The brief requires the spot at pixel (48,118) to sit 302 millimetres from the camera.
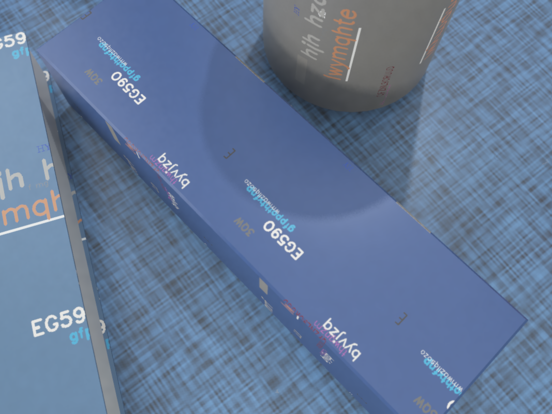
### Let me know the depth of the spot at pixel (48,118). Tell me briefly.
The distance from the camera to the spot at pixel (48,118) is 221 millimetres.

